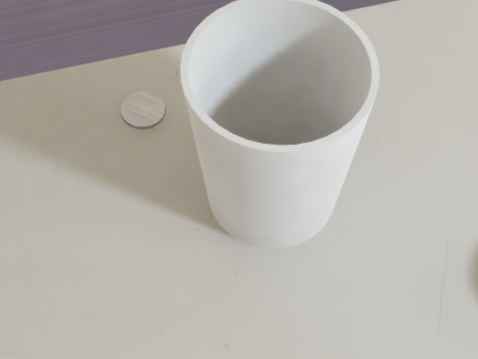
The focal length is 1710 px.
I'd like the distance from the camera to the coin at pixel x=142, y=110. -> Roughly 29.4 inches.
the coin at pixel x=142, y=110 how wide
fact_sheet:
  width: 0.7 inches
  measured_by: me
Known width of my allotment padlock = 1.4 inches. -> 0.7 inches.
